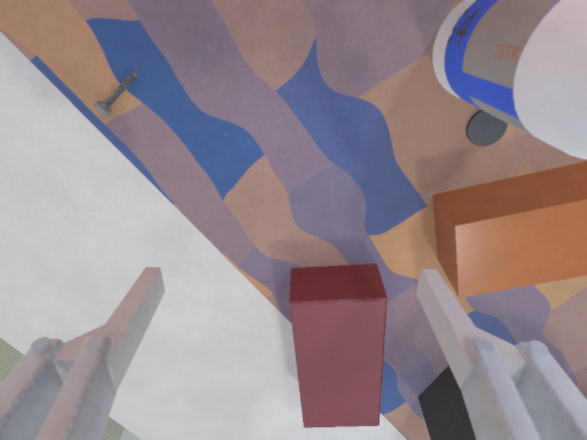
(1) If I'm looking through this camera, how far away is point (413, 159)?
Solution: 18.1 cm
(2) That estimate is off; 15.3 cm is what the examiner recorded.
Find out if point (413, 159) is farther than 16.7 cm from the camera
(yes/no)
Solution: No
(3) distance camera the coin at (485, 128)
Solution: 14.4 cm
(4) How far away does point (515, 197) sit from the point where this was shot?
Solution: 14.2 cm
